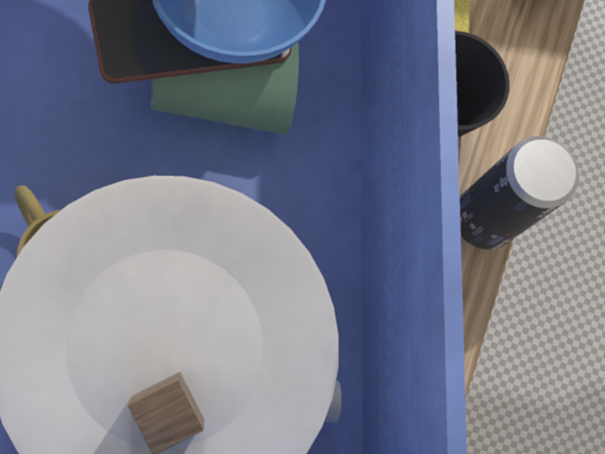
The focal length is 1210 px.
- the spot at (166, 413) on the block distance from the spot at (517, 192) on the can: 288 mm
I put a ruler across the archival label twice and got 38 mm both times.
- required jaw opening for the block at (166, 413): 40 mm
